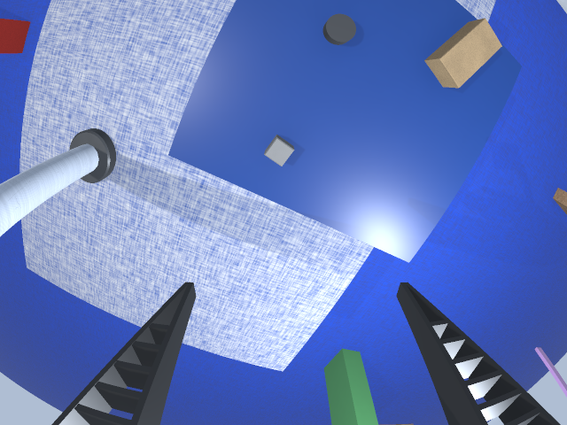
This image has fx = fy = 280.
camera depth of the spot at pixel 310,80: 36.2 cm
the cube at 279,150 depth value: 37.5 cm
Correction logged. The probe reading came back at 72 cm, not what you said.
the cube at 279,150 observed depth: 72 cm
